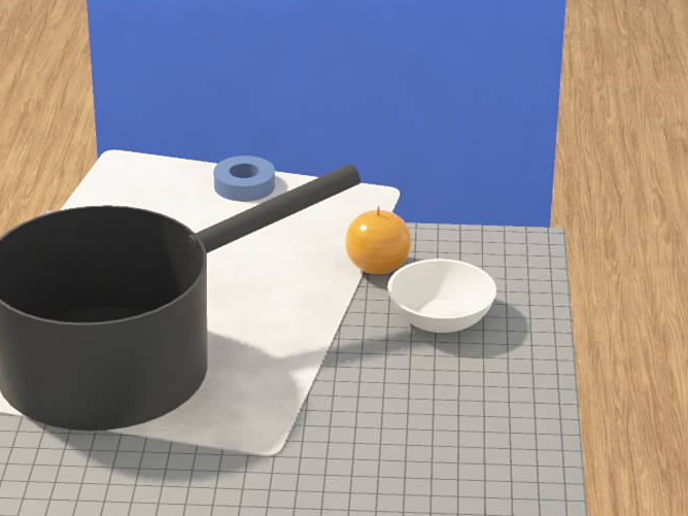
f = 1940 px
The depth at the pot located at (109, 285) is 1.87 m.
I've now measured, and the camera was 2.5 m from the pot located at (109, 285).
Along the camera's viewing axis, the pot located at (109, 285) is 2.5 m out.
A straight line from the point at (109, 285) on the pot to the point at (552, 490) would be 0.65 m long.
